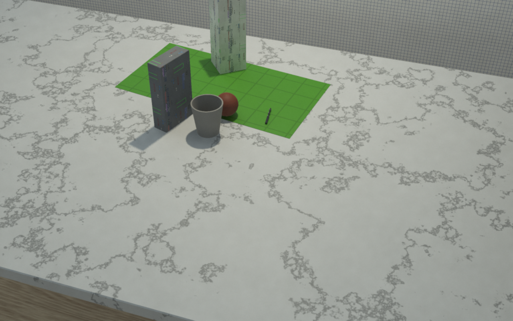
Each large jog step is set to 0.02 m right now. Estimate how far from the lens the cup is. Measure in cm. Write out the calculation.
True size ≈ 10.1 cm
Edge pixels: (206, 94), (206, 137)
Size in the image = 137 − 94 = 43 px
Focal length ≈ 650 px
Depth = focal length × true size / size in the image = 650 × 10.1 / 43 = 152.7 cm
